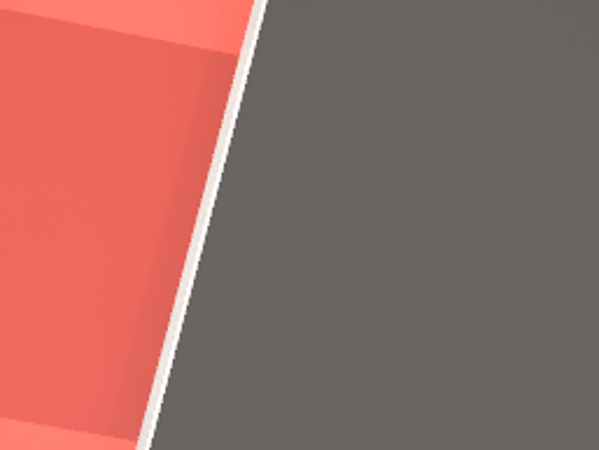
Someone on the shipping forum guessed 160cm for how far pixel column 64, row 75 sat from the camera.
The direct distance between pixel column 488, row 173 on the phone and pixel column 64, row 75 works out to 6.2cm.
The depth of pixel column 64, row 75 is 14.1cm.
